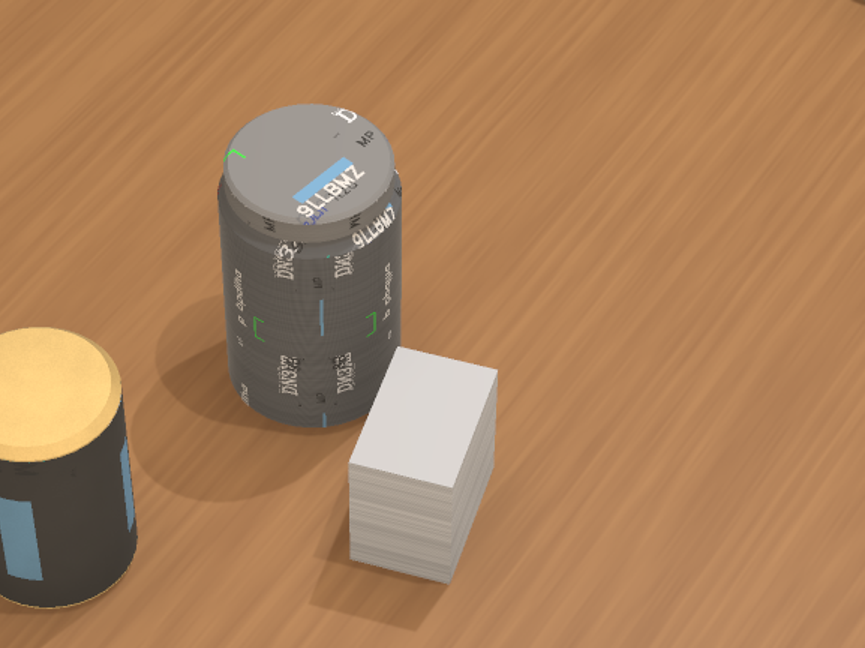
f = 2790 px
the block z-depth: 1192 mm.
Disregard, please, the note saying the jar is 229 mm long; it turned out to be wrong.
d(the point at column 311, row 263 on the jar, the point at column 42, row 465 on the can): 149 mm.
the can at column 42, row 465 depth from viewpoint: 1146 mm.
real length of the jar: 152 mm.
